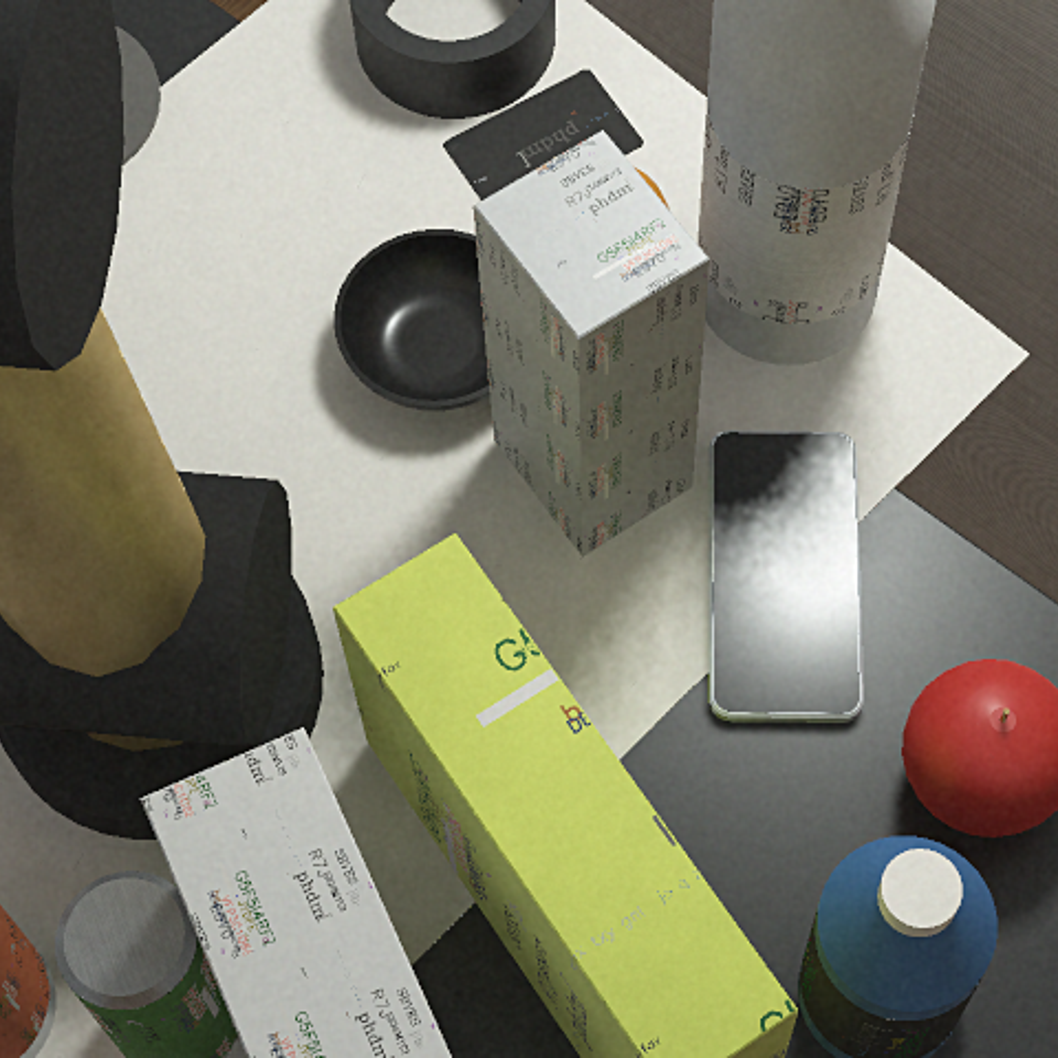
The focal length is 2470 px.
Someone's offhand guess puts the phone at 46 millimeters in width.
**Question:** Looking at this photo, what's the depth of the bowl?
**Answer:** 1178 millimeters

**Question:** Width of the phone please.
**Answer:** 68 millimeters

